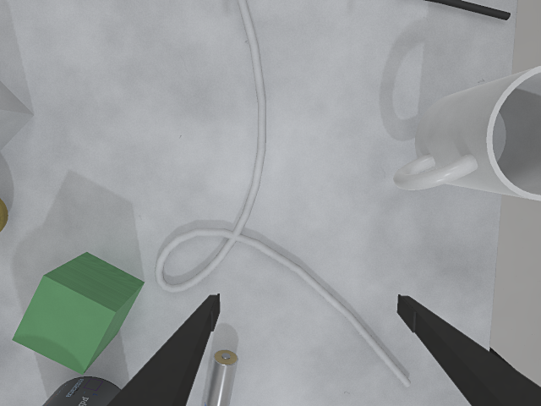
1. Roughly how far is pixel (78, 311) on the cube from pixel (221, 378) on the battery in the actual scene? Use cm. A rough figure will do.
Somewhere around 12 cm.
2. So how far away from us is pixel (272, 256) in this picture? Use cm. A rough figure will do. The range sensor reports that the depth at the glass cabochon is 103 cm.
27 cm or so.
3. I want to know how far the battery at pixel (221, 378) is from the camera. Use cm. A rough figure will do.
It's 27 cm away.
